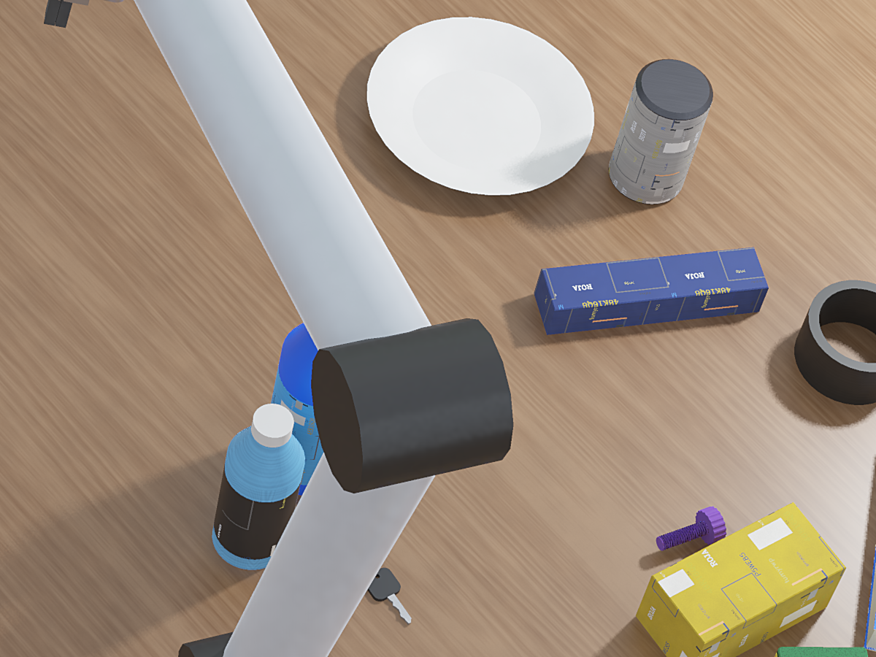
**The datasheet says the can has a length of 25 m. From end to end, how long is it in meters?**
That 25 m doesn't fit this picture. I'd estimate 0.13 m.

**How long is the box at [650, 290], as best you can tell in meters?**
0.19 m

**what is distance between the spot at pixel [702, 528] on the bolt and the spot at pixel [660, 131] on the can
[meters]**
0.35 m

